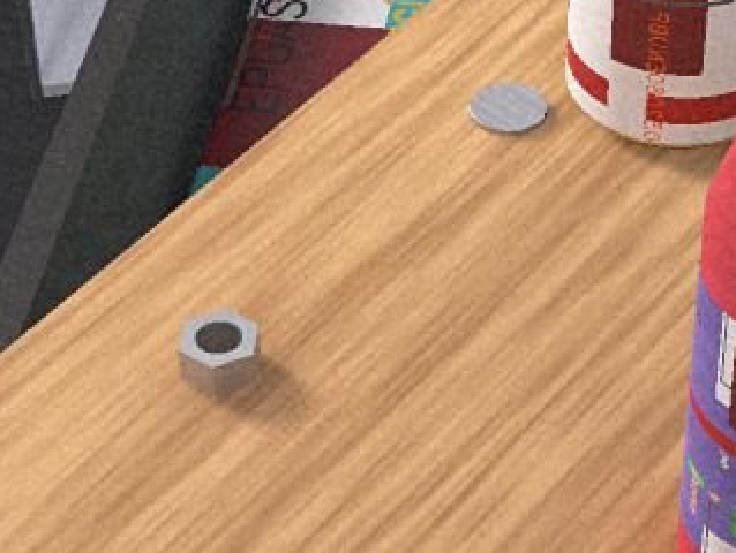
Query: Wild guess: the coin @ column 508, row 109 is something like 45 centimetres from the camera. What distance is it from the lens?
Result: Estimated at 61.7 centimetres.
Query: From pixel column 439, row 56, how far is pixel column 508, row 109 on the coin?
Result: Around 2.9 centimetres.
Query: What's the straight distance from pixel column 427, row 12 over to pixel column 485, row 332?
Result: I get 11.9 centimetres.
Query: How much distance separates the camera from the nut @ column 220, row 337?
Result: Approximately 55.7 centimetres.
